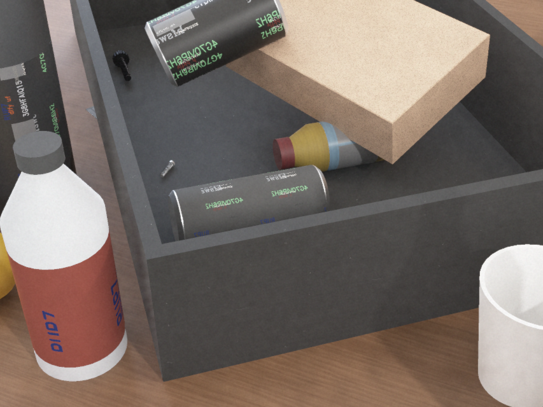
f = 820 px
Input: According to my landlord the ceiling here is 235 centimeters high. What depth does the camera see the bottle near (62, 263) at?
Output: The distance from the camera to the bottle near (62, 263) is 52.9 centimeters.
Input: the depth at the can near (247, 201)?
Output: The range from the camera to the can near (247, 201) is 68.5 centimeters.
